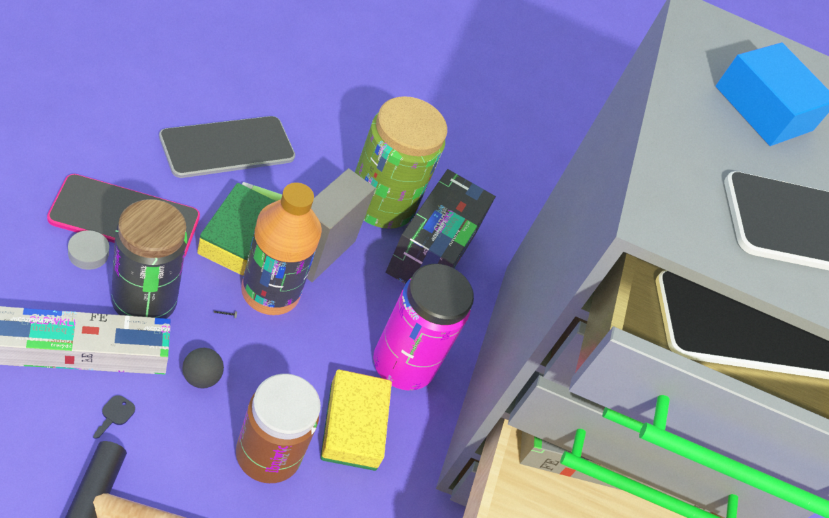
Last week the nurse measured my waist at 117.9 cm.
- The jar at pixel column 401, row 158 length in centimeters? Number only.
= 15.7
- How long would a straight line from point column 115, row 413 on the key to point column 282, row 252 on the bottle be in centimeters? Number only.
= 21.8
